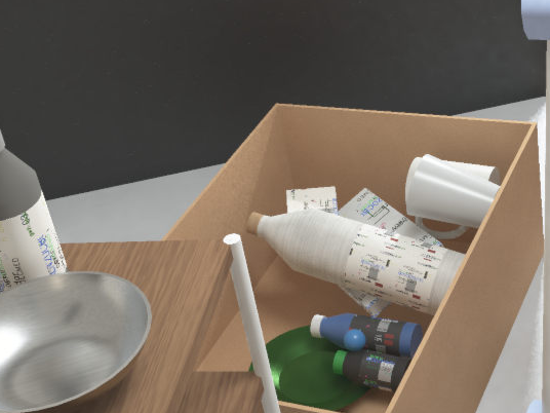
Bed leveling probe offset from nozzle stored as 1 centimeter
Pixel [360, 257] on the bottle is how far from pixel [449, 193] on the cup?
around 14.2 centimeters
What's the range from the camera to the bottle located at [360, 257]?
around 152.4 centimeters
